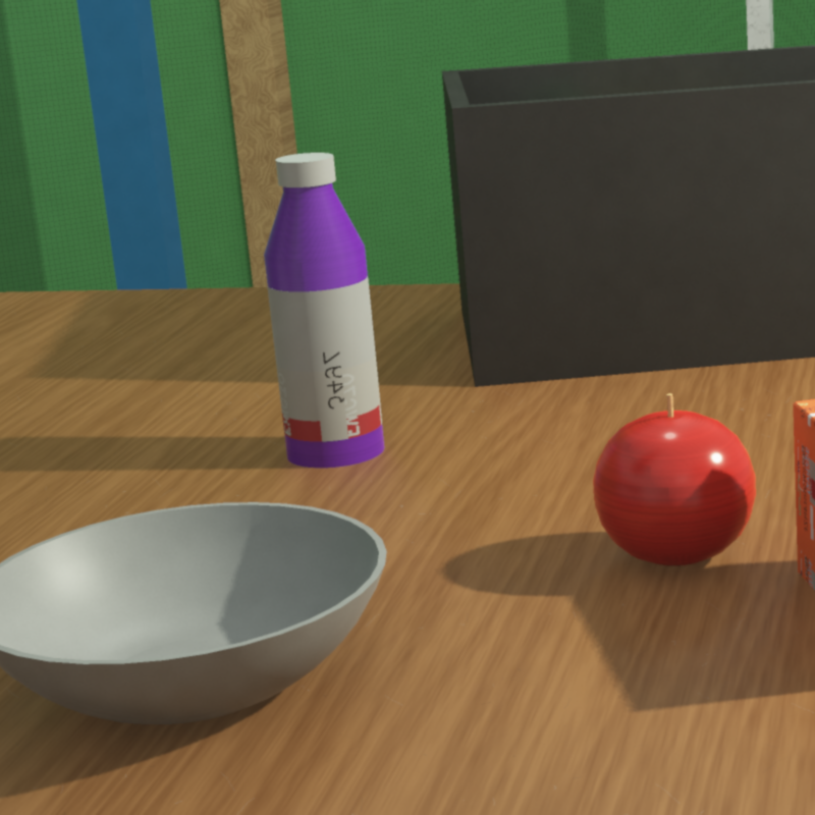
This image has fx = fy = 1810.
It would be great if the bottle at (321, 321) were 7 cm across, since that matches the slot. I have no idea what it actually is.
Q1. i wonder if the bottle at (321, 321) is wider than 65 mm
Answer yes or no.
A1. no

